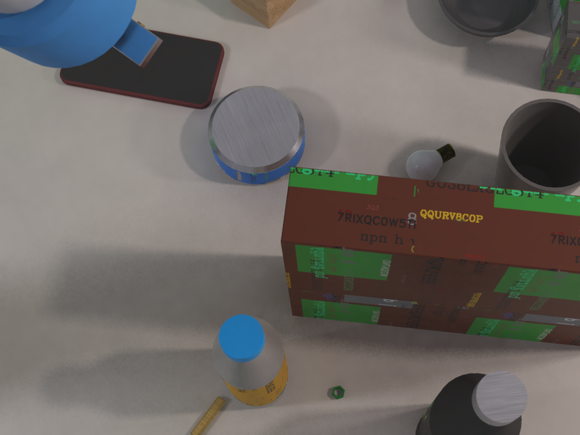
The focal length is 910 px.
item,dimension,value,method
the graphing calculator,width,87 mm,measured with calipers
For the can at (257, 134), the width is 84 mm.
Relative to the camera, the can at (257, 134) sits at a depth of 798 mm.
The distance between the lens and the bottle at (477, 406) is 531 mm.
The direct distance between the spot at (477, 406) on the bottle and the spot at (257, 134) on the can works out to 358 mm.
